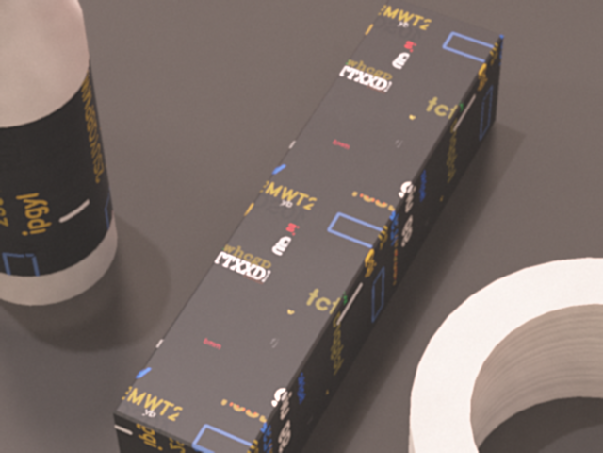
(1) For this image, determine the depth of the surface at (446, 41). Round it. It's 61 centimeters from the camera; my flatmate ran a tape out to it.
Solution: That's given as 61 centimeters.
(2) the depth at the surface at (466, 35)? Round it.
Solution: 61 centimeters from the camera.
